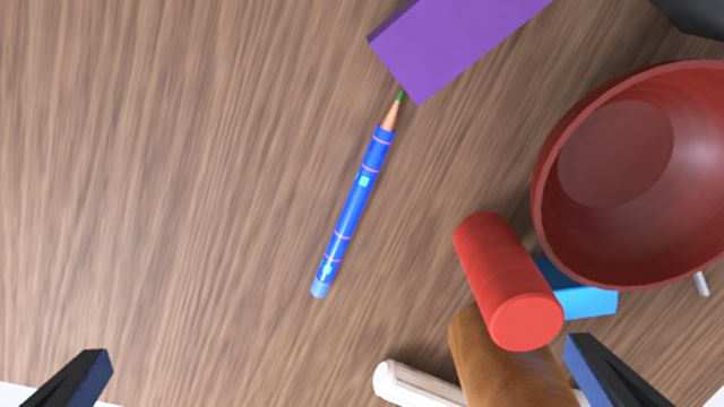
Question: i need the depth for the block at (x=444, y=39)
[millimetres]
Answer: 191 millimetres

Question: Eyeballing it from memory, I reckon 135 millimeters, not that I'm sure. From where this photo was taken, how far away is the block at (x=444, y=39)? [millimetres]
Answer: 191 millimetres

